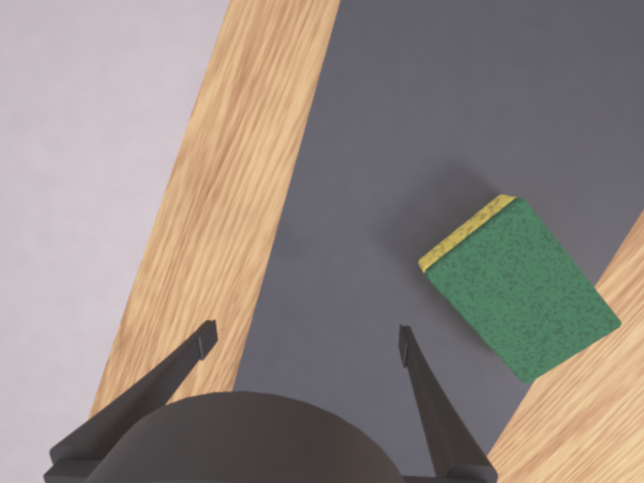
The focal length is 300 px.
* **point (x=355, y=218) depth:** 193 millimeters
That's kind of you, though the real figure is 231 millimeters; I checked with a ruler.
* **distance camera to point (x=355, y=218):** 231 millimeters
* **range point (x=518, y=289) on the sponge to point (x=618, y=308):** 106 millimeters
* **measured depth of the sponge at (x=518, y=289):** 199 millimeters
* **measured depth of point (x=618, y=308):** 226 millimeters
